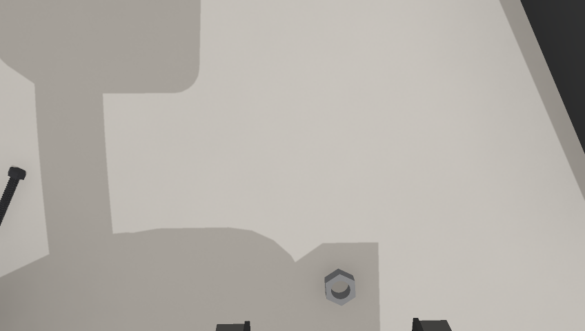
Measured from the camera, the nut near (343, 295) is 16.3 cm away.
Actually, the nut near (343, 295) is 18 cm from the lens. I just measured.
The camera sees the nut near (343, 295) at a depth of 18 cm.
